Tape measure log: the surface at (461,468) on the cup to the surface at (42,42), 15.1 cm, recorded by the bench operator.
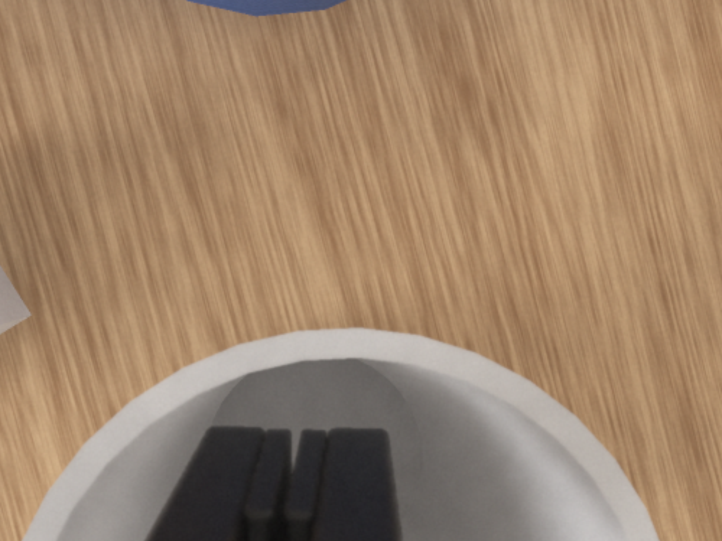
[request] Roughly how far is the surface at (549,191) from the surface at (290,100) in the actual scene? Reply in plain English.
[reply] In the real scene, the surface at (549,191) and the surface at (290,100) are separated by 7.2 cm, point to point.
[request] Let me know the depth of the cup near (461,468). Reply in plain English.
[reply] Seen from the camera, the cup near (461,468) lies at a depth of 24.8 cm.
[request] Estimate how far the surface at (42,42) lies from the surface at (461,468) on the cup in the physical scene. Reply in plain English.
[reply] The 3D distance between the surface at (461,468) on the cup and the surface at (42,42) comes to 15.1 cm.
